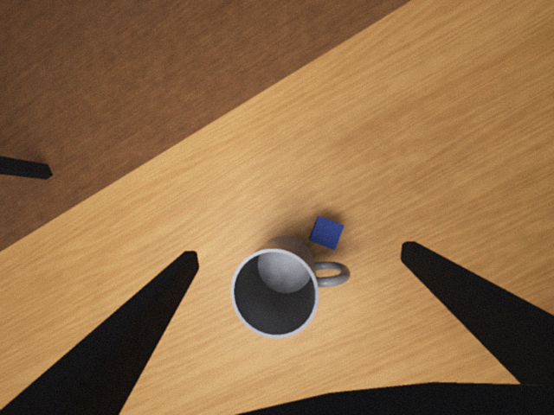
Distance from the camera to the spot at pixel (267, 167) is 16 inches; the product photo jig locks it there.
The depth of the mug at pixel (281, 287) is 16 inches.
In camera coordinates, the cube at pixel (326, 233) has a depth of 14 inches.
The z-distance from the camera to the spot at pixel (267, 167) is 16 inches.
